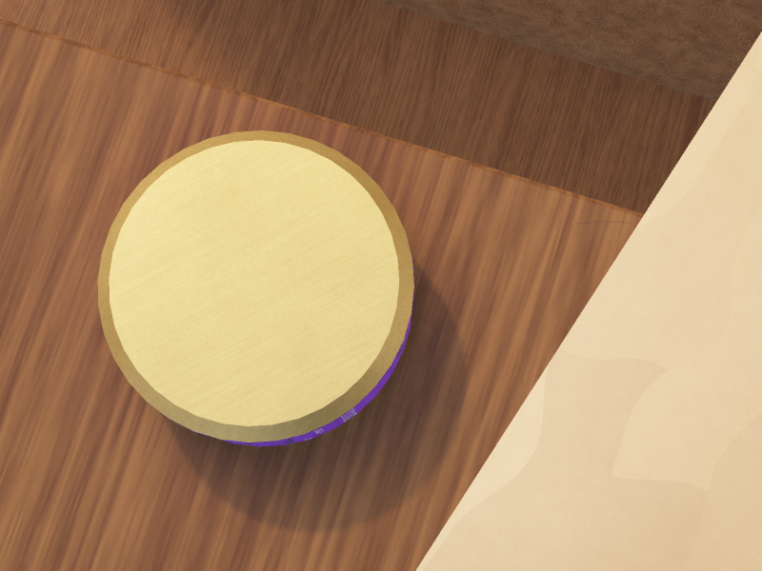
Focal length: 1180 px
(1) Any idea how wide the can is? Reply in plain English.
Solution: 8.4 centimetres
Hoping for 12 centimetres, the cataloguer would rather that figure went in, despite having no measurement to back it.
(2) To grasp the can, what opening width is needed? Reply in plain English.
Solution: The can: about 8.4 centimetres.
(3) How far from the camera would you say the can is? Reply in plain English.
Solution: The depth is 31.2 centimetres.
